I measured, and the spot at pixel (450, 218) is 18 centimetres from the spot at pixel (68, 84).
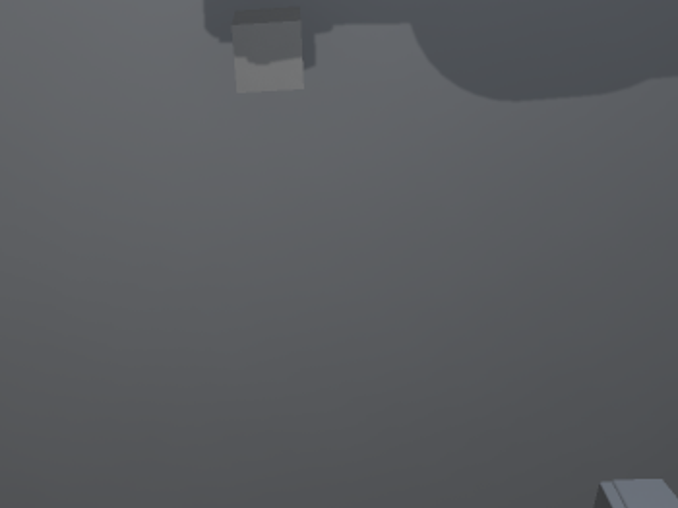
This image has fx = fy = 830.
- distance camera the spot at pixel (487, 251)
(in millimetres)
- roughly 398 mm
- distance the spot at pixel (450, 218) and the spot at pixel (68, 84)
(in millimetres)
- 180 mm
